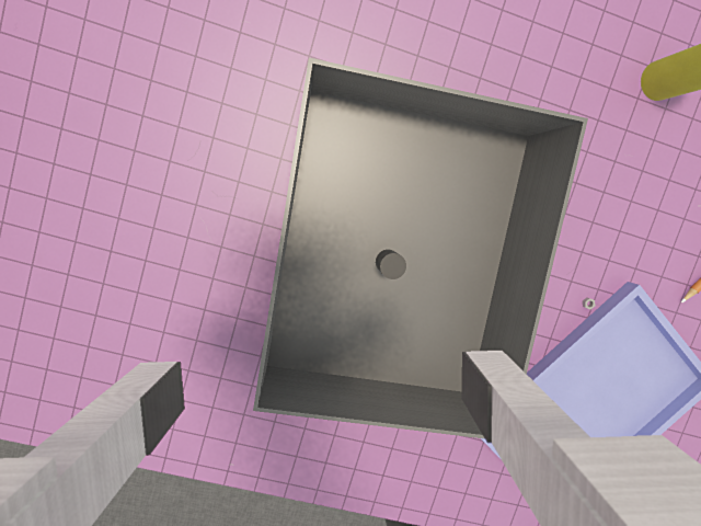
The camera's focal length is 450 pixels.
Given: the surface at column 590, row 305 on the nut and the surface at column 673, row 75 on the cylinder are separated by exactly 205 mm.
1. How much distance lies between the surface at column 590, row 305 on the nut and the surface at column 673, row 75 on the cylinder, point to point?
205 mm
